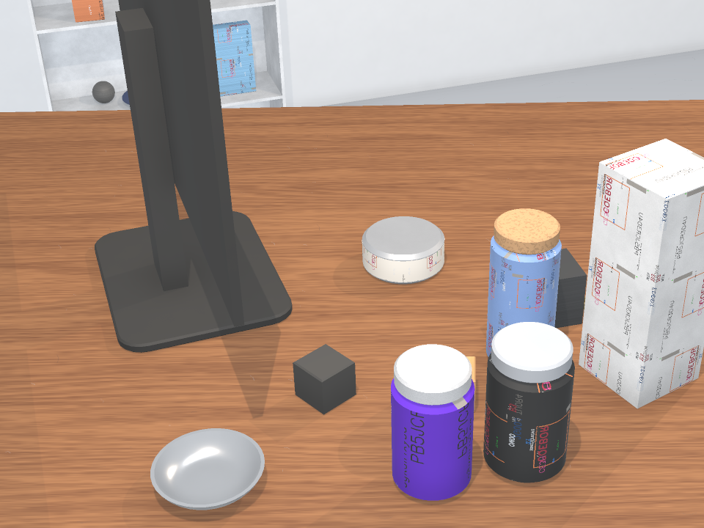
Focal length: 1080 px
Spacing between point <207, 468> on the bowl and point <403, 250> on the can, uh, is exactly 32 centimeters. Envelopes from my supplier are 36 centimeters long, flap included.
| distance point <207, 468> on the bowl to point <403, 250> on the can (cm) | 32 |
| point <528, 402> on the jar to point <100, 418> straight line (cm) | 37 |
